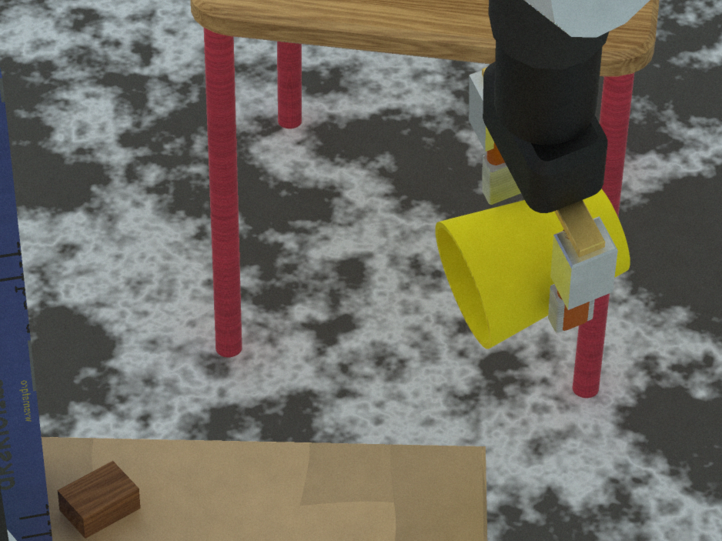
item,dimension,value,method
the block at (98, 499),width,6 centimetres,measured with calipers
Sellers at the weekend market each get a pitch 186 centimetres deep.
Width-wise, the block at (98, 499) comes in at 6 centimetres.
